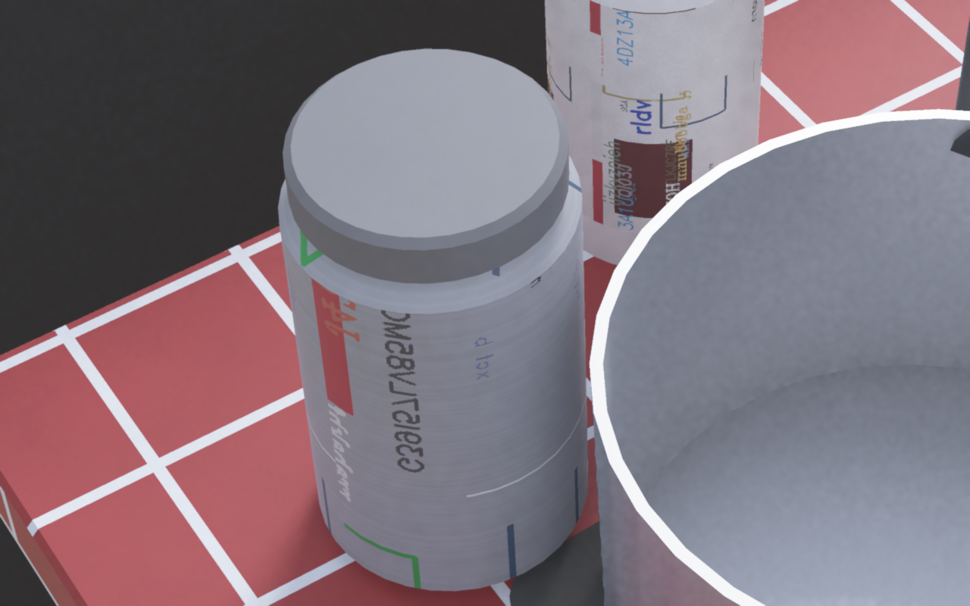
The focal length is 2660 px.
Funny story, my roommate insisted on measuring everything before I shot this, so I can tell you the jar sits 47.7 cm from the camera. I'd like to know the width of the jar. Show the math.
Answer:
Distance ~ 47.7 cm (your figure)
Edges: (293, 323), (584, 316)
Span in pixels = sqrt((584 - 293)**2 + (323 - 316)**2) = 291 px
Real span = distance * span in pixels / focal length = 47.7 * 291 / 2660 = 5.2 cm
